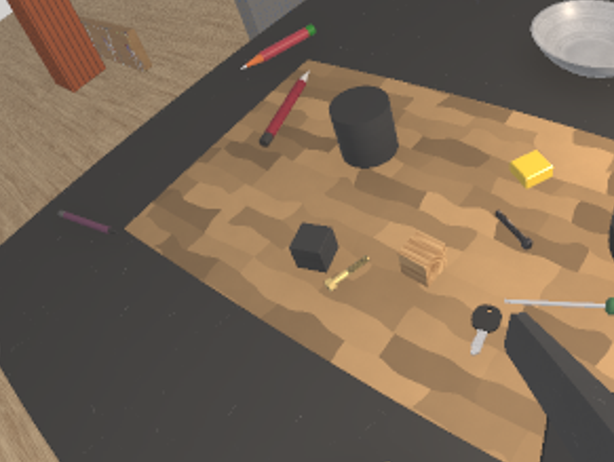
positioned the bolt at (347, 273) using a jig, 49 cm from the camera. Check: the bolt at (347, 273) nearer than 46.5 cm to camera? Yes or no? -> no
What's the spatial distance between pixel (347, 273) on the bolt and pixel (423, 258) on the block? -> Straight line: 7.1 cm.
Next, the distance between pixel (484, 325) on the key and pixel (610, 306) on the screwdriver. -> 10.1 cm
